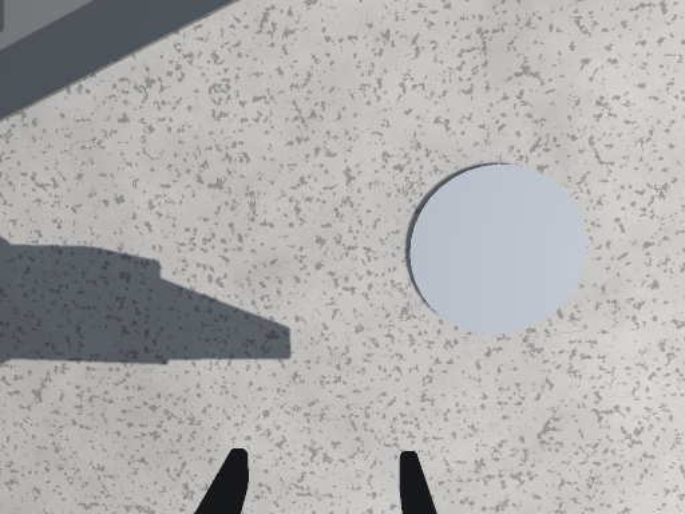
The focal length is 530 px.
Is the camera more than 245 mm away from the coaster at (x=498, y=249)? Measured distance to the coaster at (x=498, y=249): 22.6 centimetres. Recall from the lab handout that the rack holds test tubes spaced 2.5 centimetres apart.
Nope.

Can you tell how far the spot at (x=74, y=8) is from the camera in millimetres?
About 909 mm.

